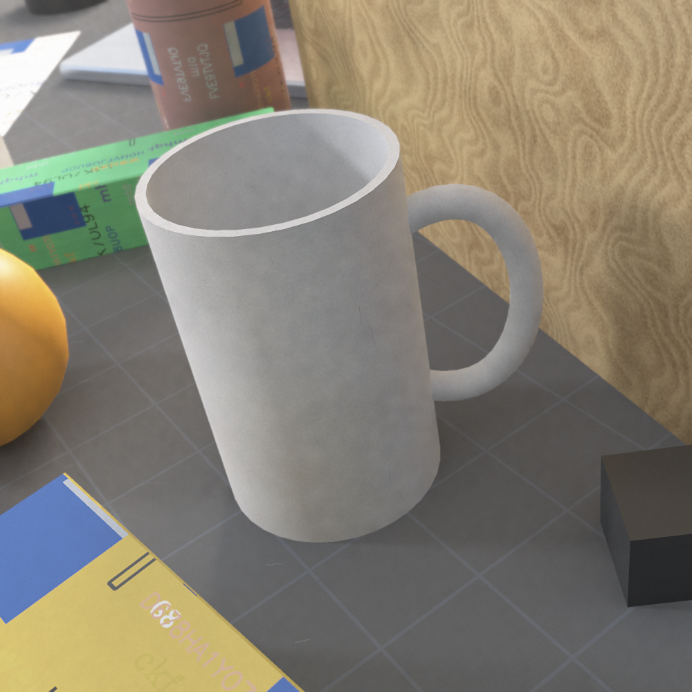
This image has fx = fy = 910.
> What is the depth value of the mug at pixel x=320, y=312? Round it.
9 inches
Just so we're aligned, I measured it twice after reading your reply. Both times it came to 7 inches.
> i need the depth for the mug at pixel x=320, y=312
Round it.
7 inches
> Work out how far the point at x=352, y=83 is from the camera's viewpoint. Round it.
13 inches
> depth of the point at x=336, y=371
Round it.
7 inches
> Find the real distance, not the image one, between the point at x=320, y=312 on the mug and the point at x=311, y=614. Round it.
3 inches
